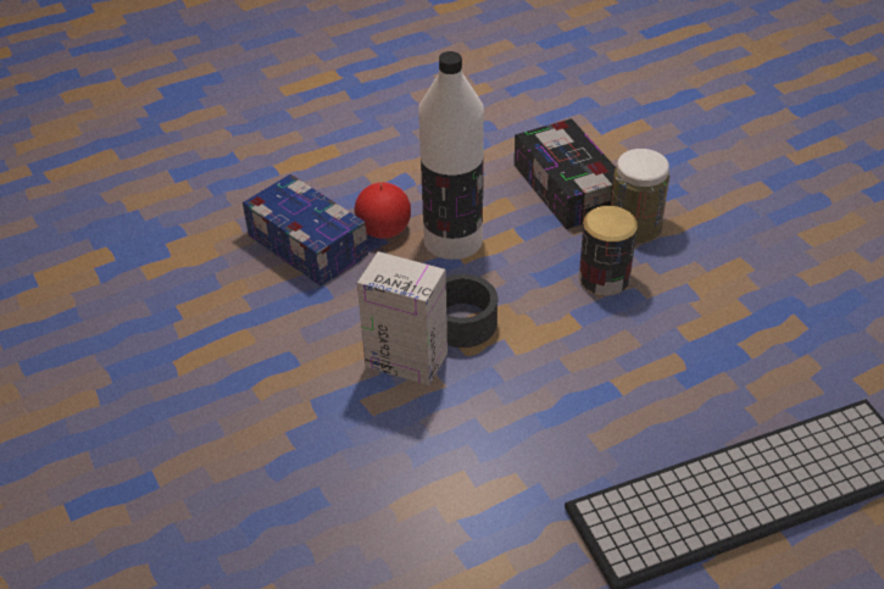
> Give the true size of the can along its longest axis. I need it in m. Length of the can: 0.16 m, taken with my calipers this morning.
0.16 m
